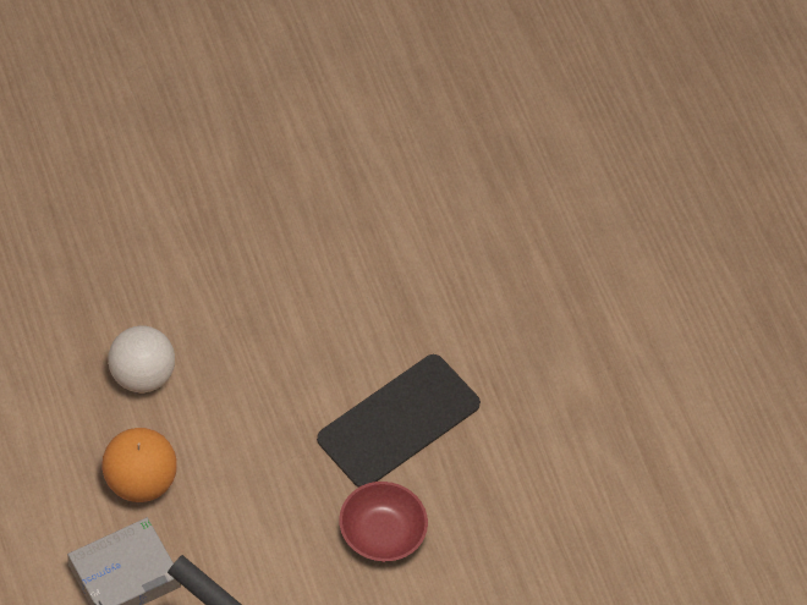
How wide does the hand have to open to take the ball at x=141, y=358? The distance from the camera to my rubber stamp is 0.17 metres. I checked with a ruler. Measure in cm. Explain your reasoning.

Depth: about 249.7 cm
Opposite edges: (108, 358), (174, 358)
Apparent span = 174 - 108 = 66 px
Focal length: about 2530 px
True span = depth * apparent span / focal length = 249.7 * 66 / 2530 = 6.5 cm
